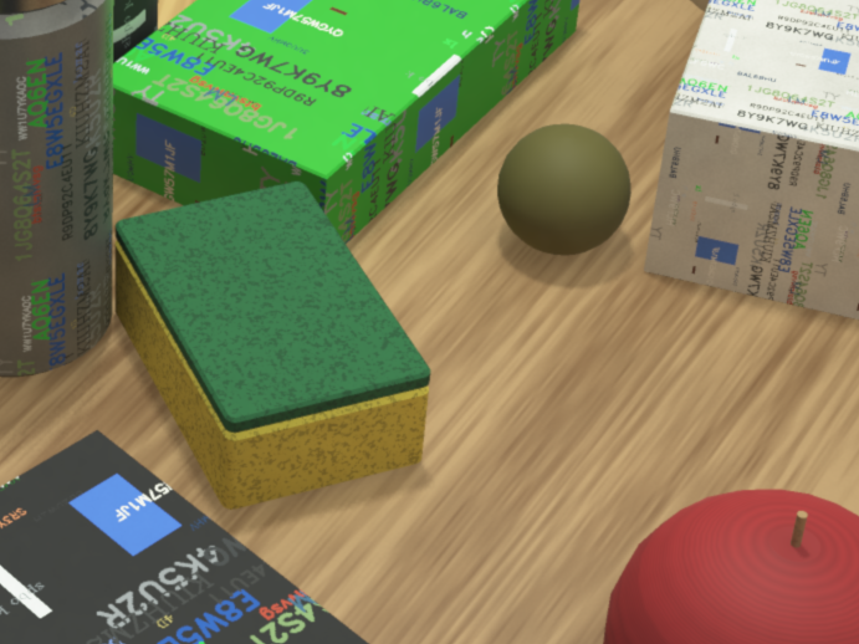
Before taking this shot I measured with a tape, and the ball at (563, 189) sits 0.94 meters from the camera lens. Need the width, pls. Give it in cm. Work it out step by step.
Depth = 94.0 cm (from the question)
Edges: (497, 189), (630, 189)
Size in the image = 630 - 497 = 133 px
Focal length ≈ 2630 px
True size = depth × size in the image / focal length = 94.0 × 133 / 2630 = 4.8 cm
